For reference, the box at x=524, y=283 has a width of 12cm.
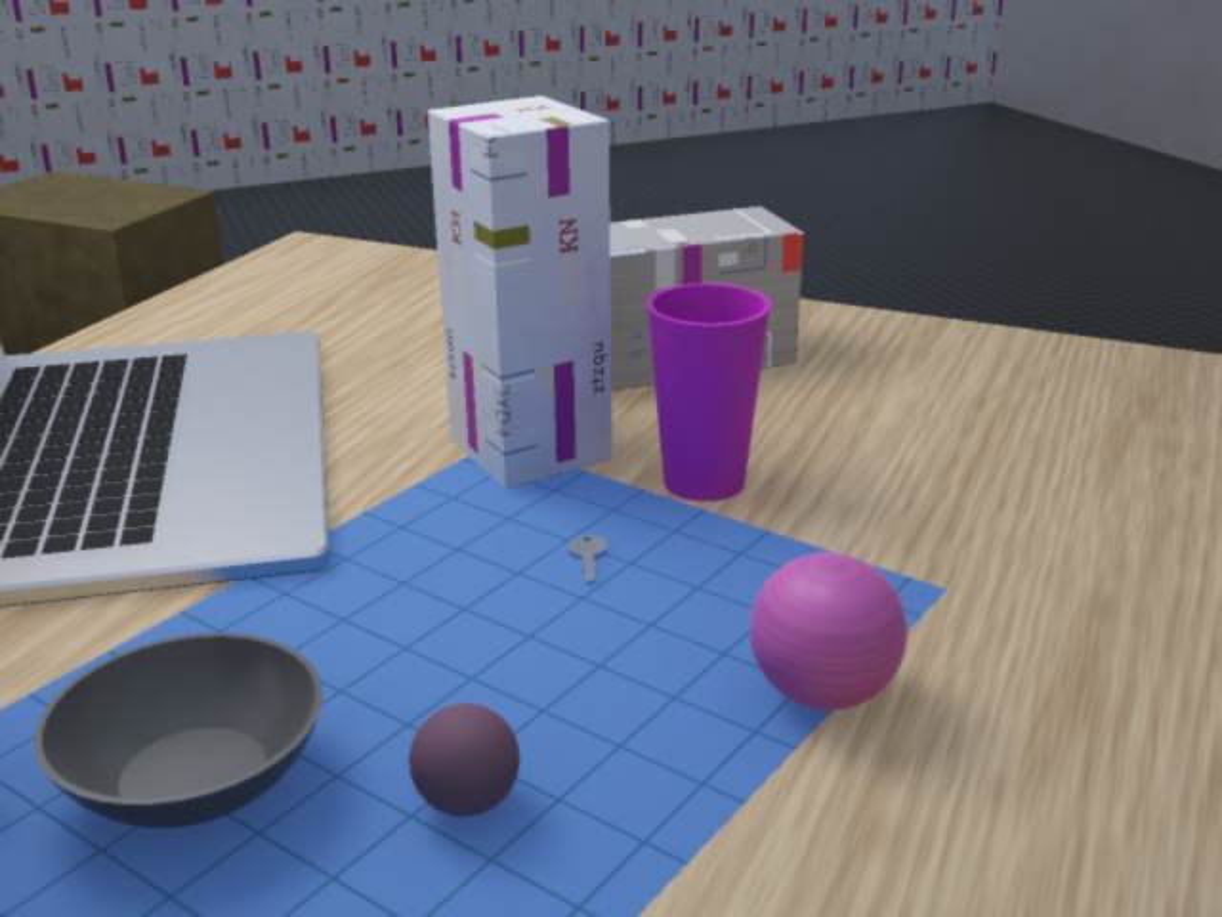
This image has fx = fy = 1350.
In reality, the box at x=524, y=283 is 12cm wide.
